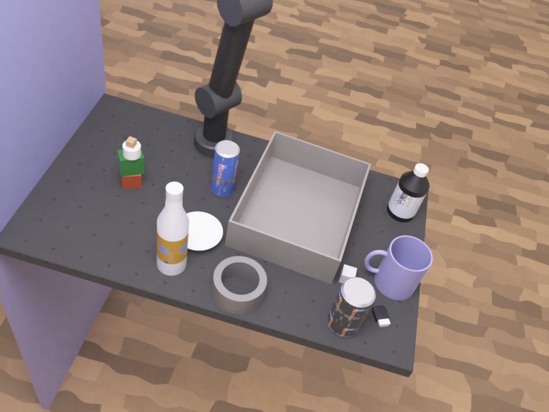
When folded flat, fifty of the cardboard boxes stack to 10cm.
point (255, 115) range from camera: 282cm
